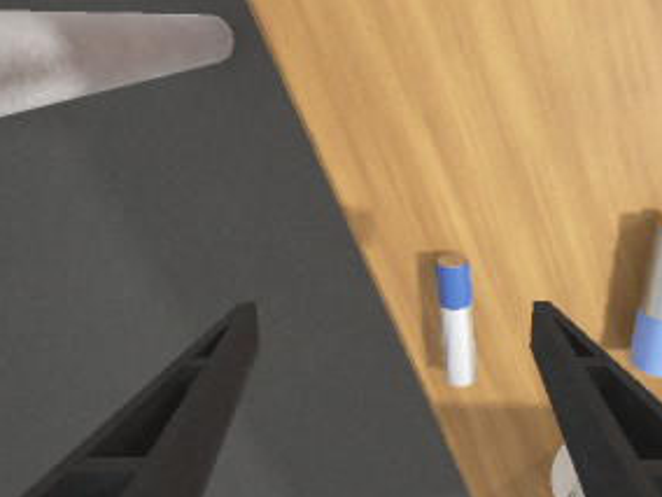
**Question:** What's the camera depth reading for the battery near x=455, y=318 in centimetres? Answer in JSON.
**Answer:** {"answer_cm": 16.1}

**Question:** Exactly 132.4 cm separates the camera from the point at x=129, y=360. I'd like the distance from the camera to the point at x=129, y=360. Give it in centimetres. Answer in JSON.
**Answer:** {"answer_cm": 132.4}

